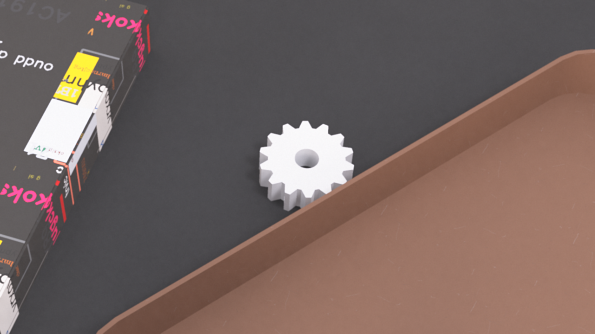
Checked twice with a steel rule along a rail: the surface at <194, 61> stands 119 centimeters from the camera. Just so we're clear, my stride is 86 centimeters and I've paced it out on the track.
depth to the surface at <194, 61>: 119 centimeters
